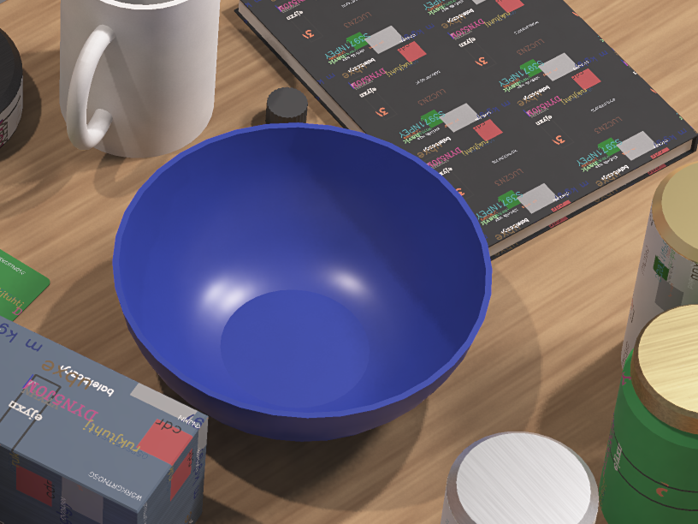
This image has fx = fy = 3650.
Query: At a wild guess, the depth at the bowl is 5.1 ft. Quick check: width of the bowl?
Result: 0.6 ft
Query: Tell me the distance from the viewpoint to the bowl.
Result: 5.9 ft
